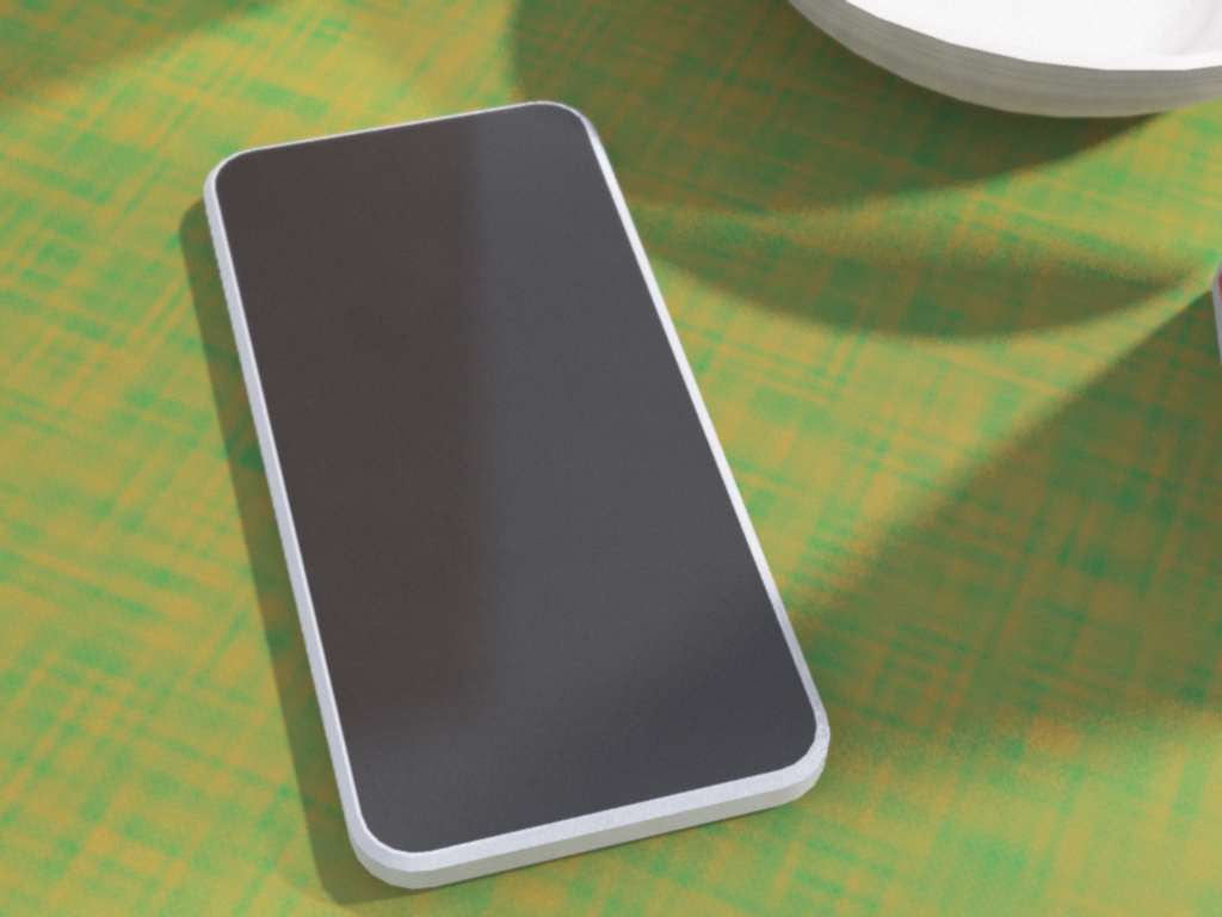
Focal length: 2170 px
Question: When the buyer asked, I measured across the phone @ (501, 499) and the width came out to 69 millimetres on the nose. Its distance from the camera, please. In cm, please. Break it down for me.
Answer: Physical span = 6.9 cm (your figure)
Edge pixels: (279, 532), (714, 432)
Span in pixels = √((714 - 279)² + (532 - 432)²) = 446 px
Distance from the camera = focal length · physical span / span in pixels = 2170 · 6.9 / 446 = 33.6 cm
